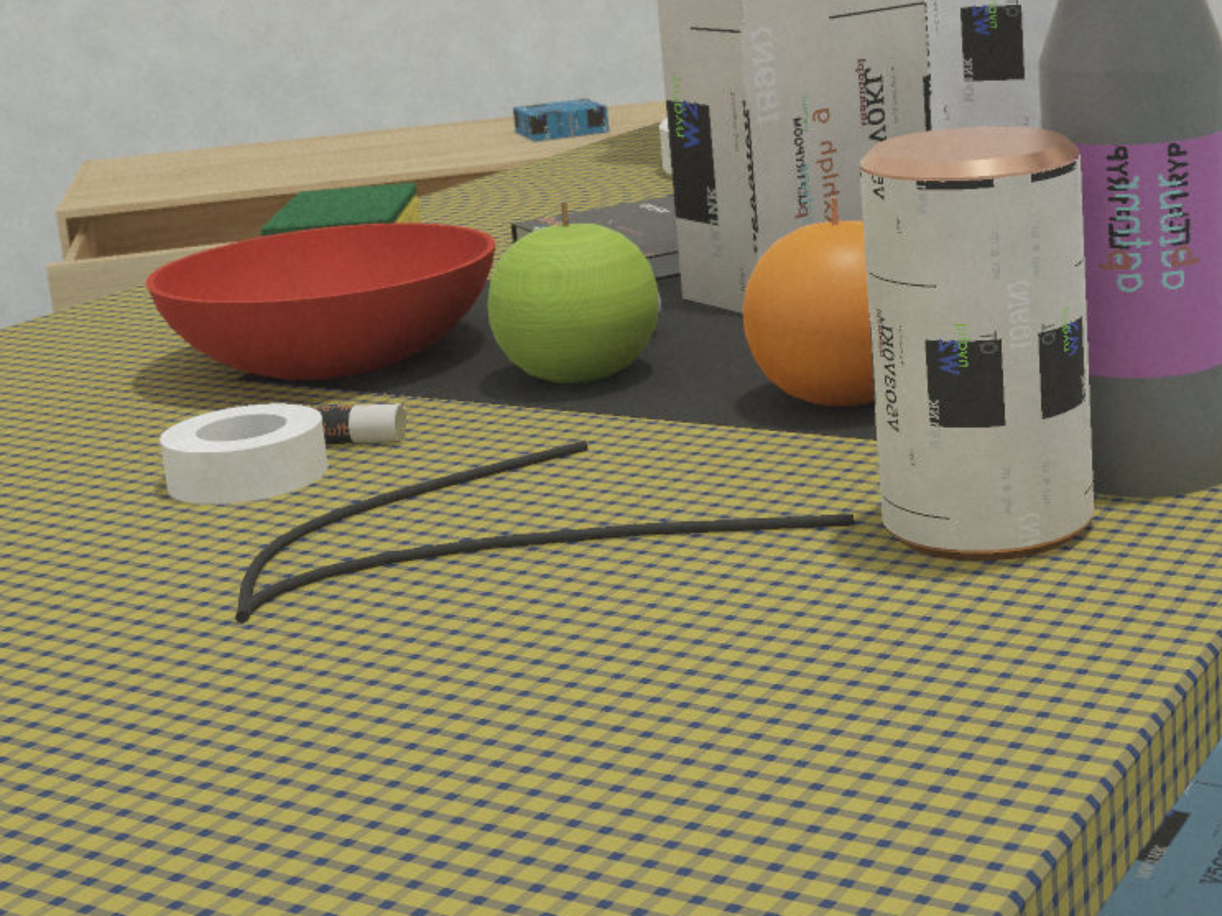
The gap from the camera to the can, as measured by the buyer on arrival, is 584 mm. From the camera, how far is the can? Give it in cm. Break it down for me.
Depth ≈ 58.4 cm (your figure)
Answer: 58.4 cm
